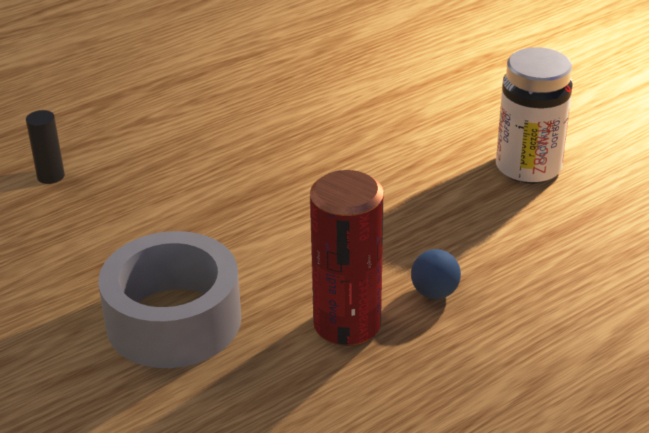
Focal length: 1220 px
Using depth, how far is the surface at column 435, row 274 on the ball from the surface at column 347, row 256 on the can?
My estimate is 10.4 cm.
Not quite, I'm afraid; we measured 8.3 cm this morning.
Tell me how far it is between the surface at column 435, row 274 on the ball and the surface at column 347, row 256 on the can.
8.3 cm, going by the figure you gave.
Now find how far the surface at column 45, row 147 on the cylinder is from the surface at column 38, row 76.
I get 16 cm.
